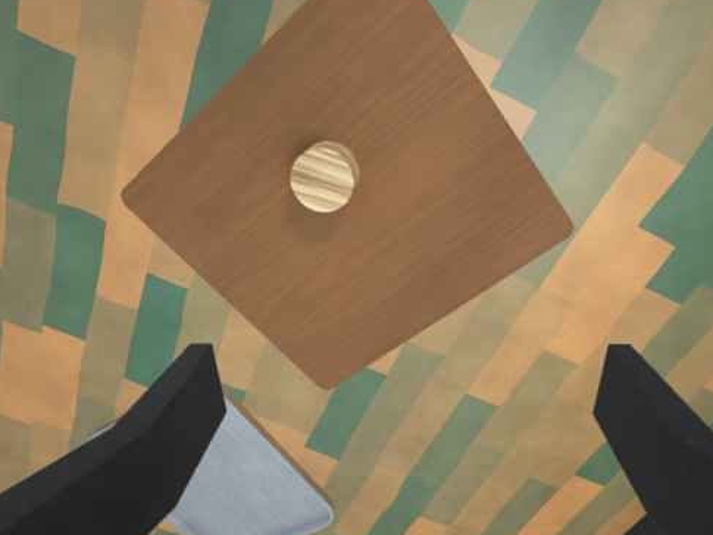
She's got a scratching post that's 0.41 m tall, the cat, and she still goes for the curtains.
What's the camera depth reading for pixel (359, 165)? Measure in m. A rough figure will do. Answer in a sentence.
It's 0.4 m away.
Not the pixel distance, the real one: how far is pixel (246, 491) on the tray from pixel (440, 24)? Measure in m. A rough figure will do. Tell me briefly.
Around 0.58 m.
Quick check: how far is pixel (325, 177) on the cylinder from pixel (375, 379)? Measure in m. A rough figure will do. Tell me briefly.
Close to 0.24 m.
